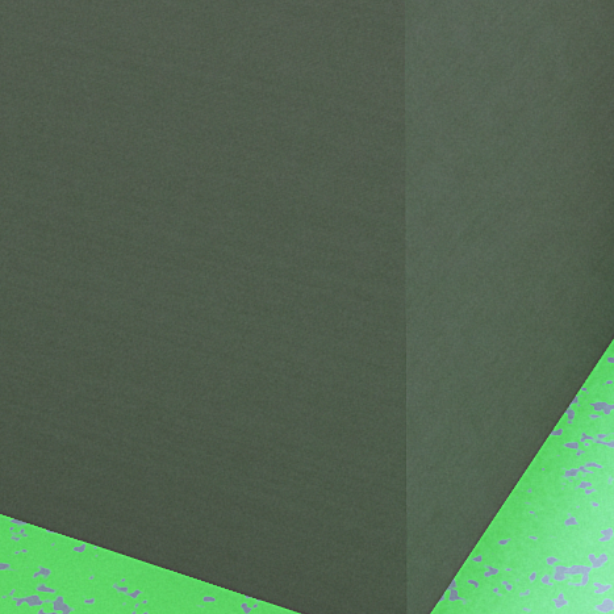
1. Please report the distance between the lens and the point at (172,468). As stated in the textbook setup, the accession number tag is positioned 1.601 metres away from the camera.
0.445 metres
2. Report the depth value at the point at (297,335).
0.409 metres
